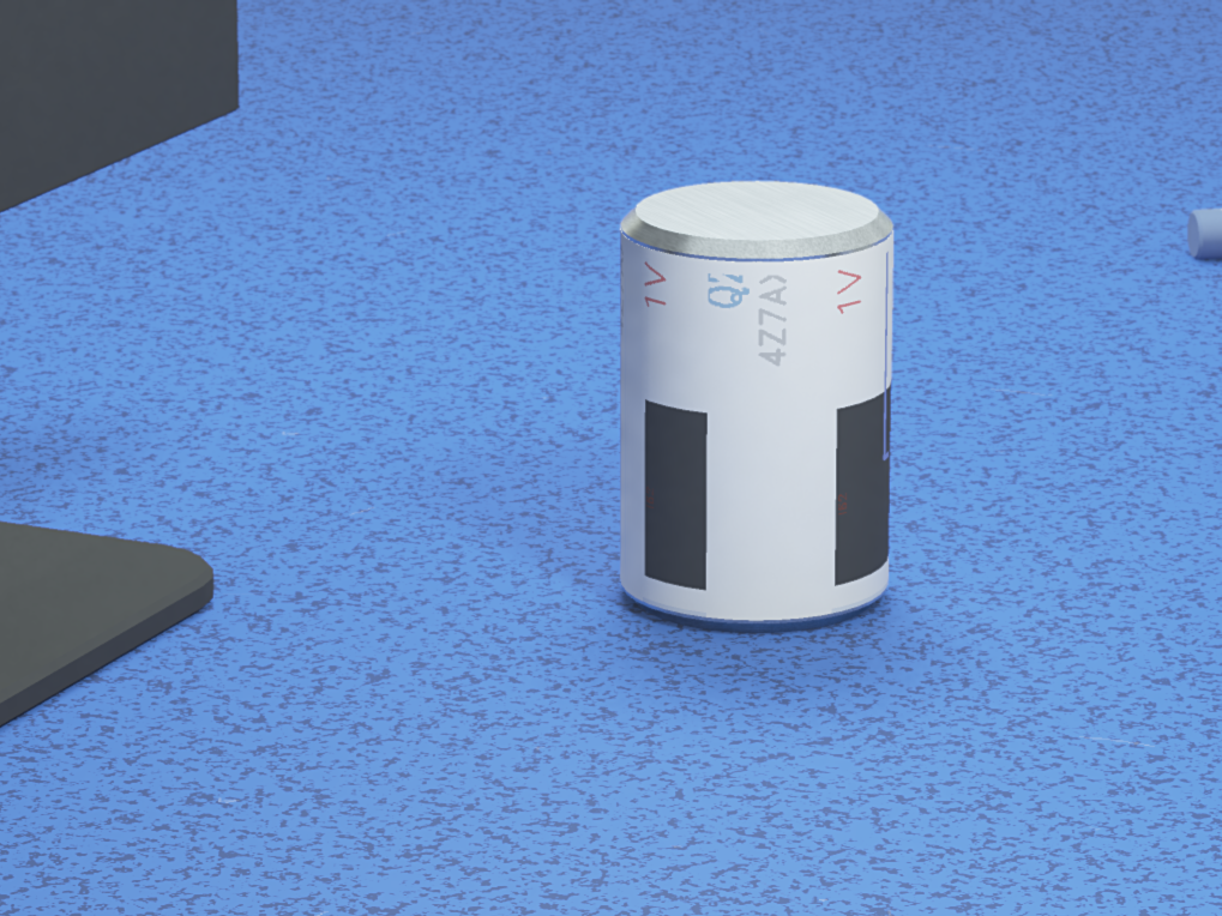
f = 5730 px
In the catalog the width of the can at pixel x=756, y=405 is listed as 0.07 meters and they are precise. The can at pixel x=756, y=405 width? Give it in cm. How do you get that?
Physical size ~ 7.0 cm (your figure)
No estimate is needed, so the answer is 7.0 cm.
